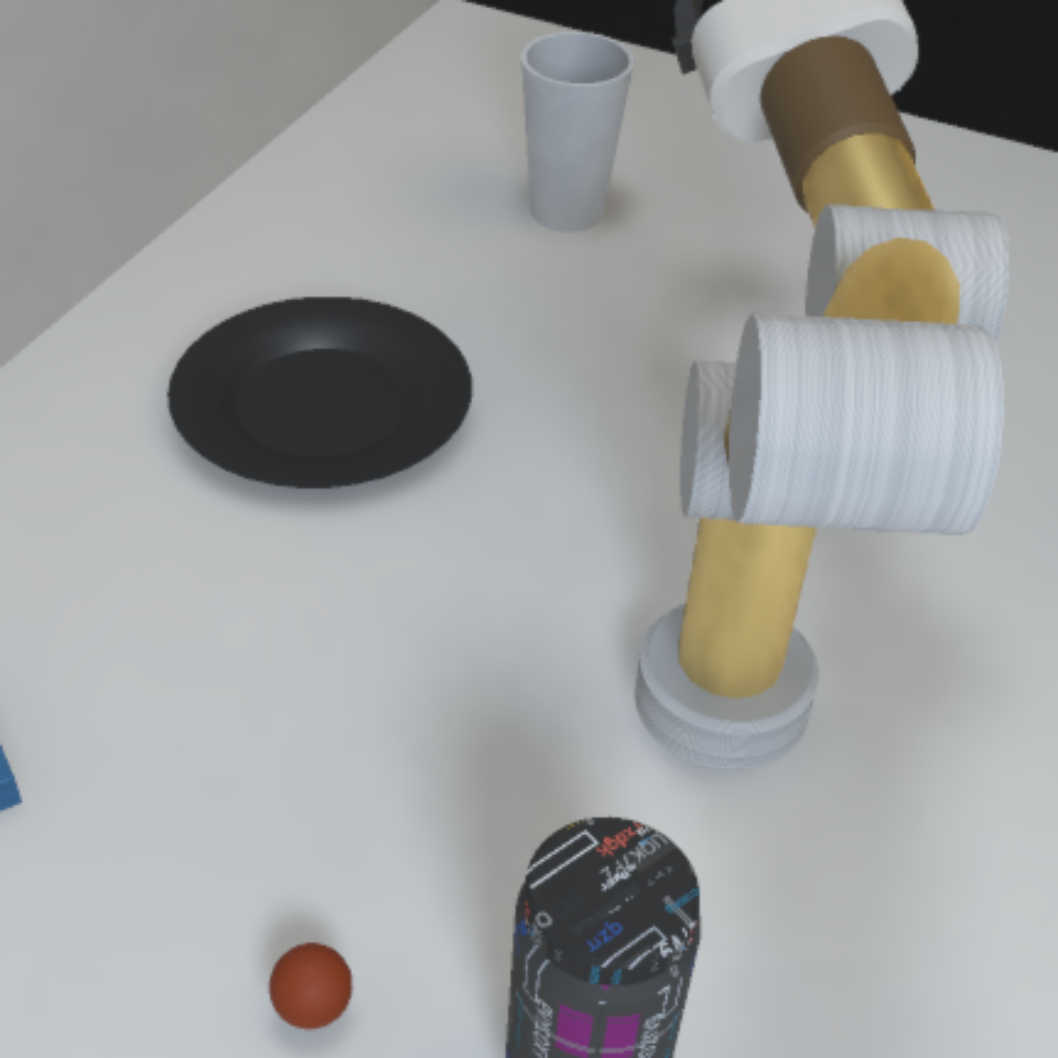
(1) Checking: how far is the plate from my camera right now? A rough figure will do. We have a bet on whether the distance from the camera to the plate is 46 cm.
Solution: 90 cm.
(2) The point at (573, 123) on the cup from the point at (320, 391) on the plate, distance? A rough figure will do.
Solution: 24 cm.
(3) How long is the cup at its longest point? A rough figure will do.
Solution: 13 cm.
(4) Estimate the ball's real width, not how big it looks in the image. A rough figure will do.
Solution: 3 cm.
